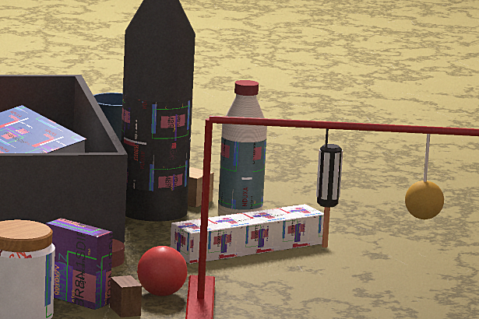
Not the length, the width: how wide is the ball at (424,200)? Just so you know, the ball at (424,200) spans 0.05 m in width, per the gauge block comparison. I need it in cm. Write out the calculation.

Actual span: about 5.0 cm (your figure)
No estimate is needed, so the answer is 5.0 cm.
